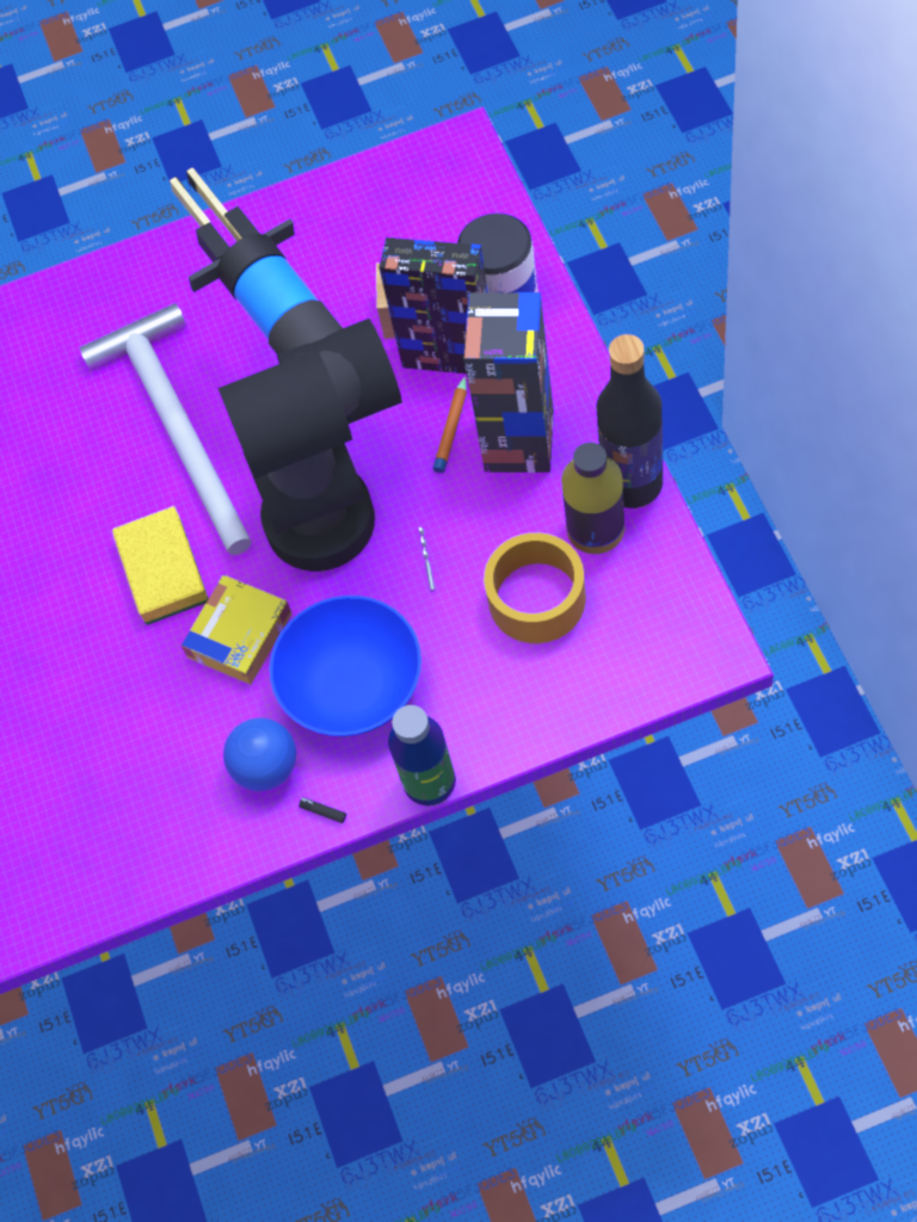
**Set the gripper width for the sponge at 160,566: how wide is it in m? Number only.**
0.07

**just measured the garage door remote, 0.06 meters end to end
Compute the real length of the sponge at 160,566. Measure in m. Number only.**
0.1

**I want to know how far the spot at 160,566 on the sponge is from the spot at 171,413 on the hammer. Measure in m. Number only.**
0.17

